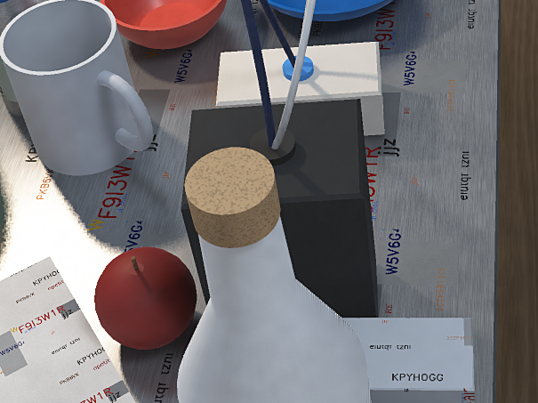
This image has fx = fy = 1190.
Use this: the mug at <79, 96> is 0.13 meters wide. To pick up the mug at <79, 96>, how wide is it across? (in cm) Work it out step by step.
Actual size ~ 13.0 cm (your figure)
So the width is 13.0 cm.
